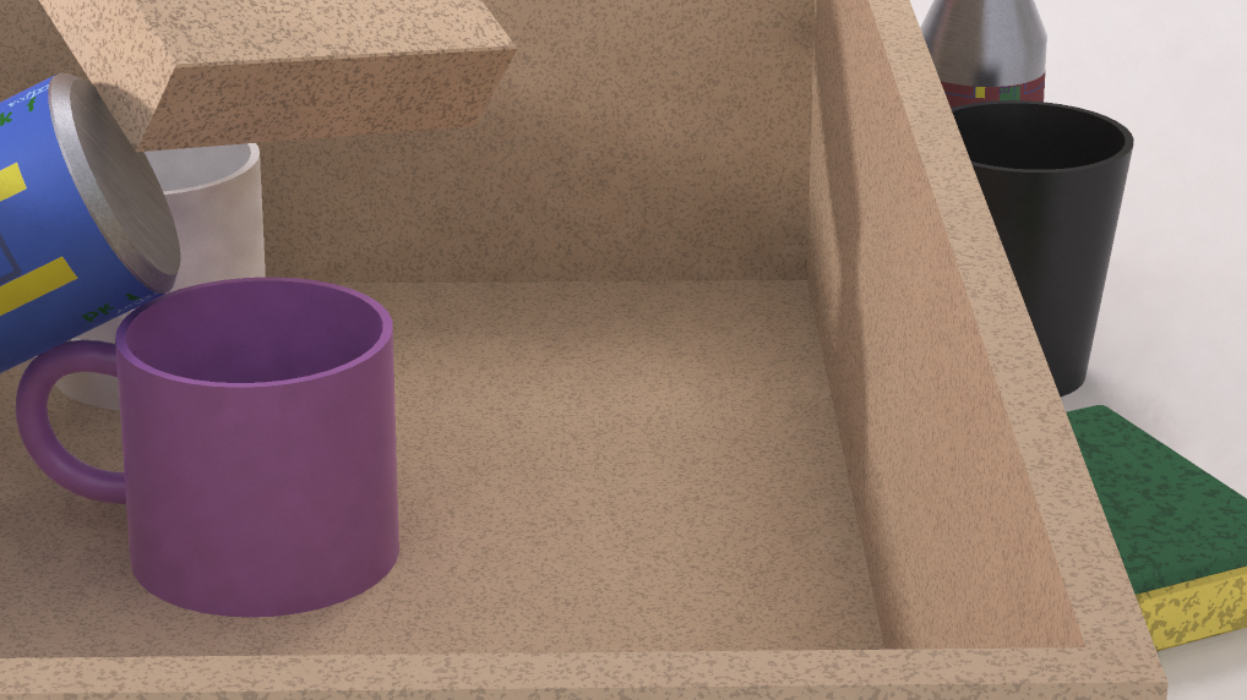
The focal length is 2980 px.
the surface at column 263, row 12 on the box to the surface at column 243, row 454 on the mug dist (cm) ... 14.3
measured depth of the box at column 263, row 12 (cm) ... 92.3
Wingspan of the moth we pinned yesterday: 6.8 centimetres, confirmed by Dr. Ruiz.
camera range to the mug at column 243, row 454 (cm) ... 87.2
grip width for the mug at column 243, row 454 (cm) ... 11.8
